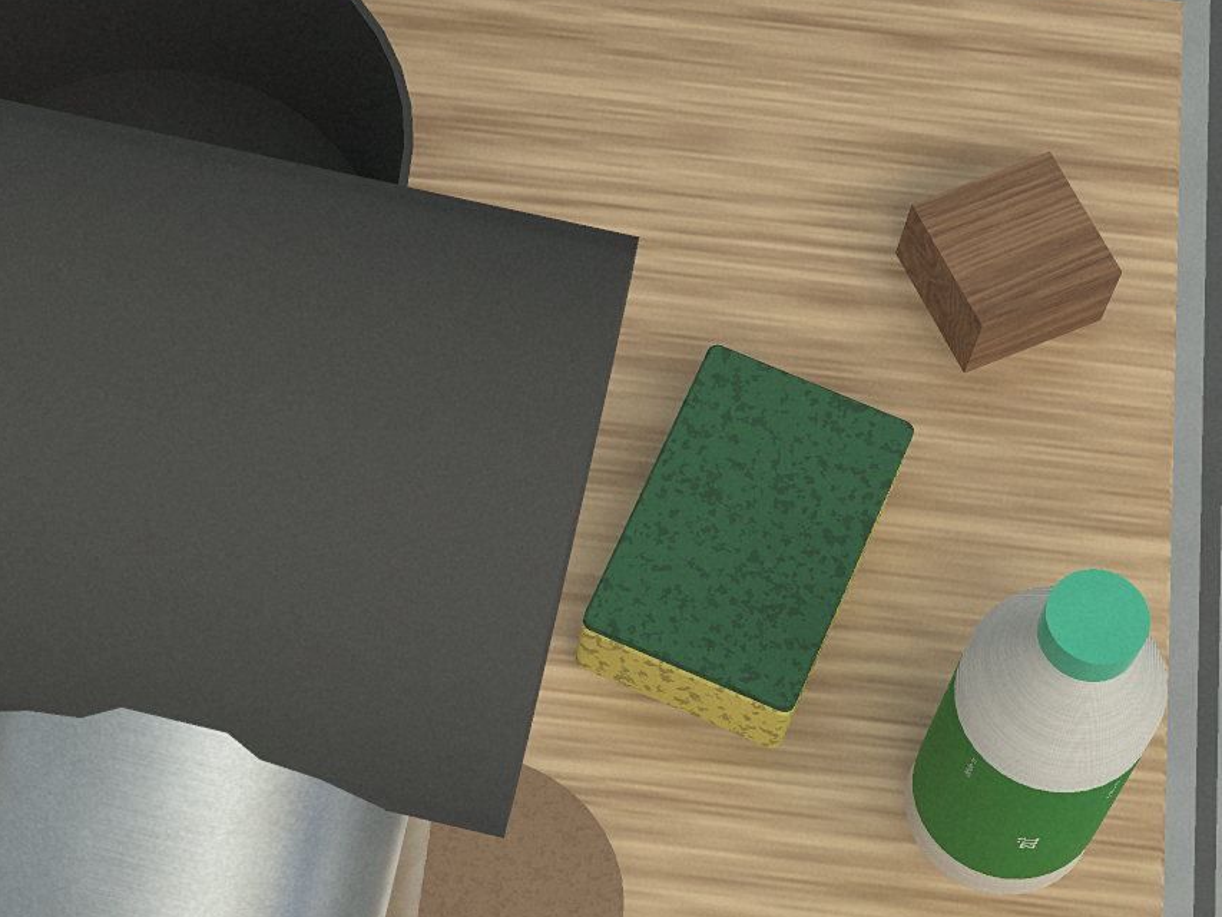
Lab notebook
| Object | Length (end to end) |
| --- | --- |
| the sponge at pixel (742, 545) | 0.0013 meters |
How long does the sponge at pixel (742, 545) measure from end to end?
Roughly 0.12 meters. The 0.0013 meters figure must have the wrong number or unit.

